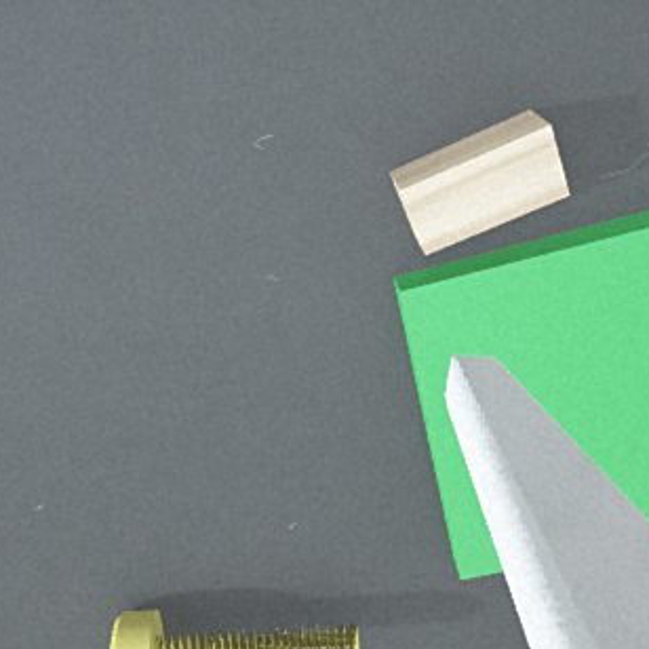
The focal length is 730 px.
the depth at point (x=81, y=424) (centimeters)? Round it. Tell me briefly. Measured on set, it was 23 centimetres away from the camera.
The camera is 23 centimetres from point (x=81, y=424).
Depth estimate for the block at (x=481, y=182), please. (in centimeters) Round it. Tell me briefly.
19 centimetres from the camera.
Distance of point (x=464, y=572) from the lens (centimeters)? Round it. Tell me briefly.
Depth: 27 centimetres.
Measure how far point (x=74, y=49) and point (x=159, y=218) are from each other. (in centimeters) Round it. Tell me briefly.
5 centimetres
